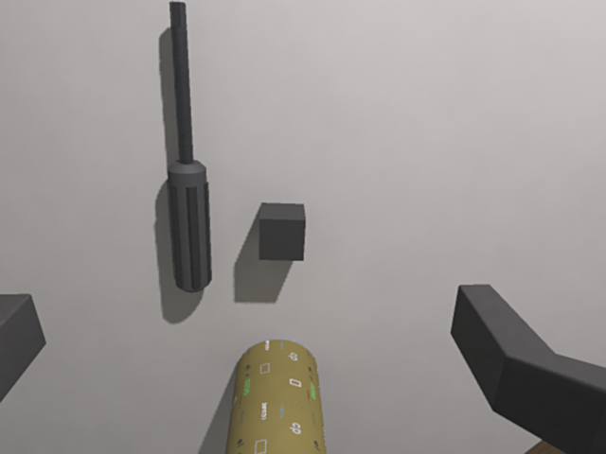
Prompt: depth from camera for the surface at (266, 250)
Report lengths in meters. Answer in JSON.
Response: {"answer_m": 0.224}

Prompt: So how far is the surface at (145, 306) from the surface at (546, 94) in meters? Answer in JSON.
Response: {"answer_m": 0.255}

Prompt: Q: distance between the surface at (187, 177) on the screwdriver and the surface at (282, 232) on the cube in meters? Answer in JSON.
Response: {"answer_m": 0.055}

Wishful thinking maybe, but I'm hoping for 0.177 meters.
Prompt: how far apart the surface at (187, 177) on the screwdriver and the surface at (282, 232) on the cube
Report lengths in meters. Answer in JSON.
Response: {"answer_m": 0.055}

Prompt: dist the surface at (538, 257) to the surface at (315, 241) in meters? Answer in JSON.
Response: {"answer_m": 0.136}

